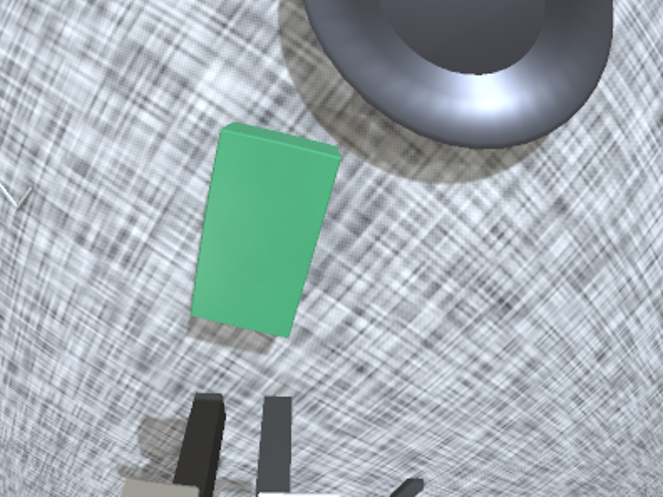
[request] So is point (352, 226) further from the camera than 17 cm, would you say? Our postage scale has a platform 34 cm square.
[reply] yes
